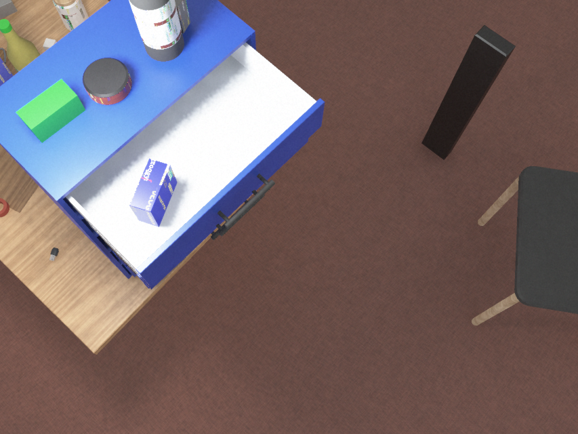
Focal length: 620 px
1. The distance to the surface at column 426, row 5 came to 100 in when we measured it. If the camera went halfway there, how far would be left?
50 in
